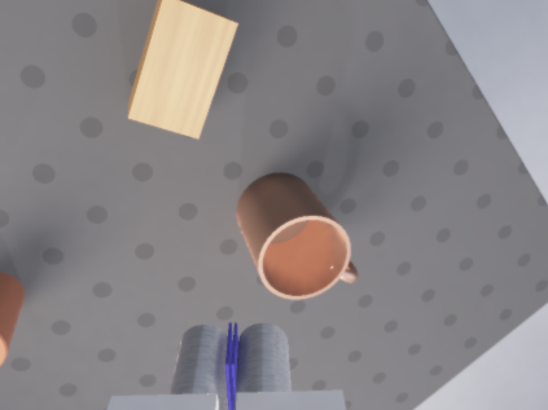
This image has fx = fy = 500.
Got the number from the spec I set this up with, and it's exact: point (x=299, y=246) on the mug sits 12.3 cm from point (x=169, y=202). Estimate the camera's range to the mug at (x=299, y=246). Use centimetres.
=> approx. 45.2 cm
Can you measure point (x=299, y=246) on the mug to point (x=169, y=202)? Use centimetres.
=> 12.3 cm
